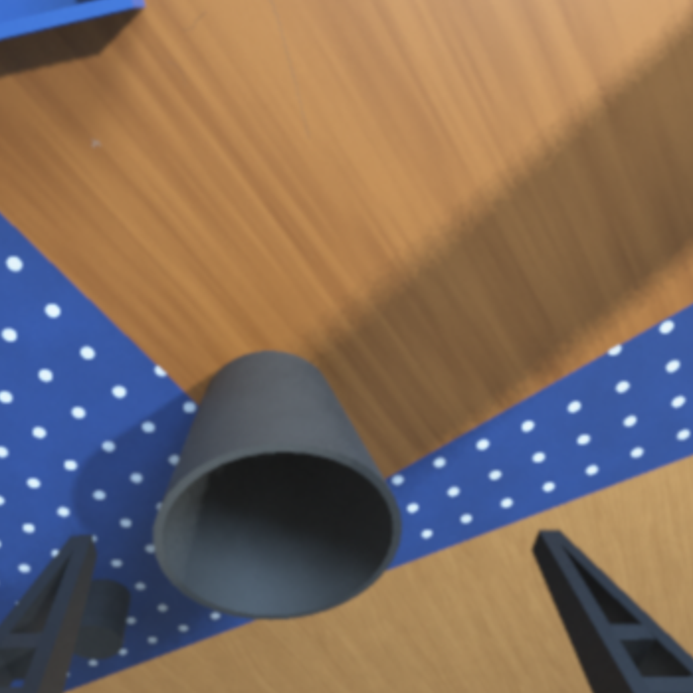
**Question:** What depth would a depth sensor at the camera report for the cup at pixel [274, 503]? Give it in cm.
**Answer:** 25.4 cm.

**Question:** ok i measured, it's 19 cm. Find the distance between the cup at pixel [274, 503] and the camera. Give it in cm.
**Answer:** 19 cm.

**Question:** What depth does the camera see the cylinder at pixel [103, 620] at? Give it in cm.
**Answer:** 21 cm.

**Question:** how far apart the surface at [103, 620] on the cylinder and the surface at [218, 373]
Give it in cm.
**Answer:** 11.3 cm.

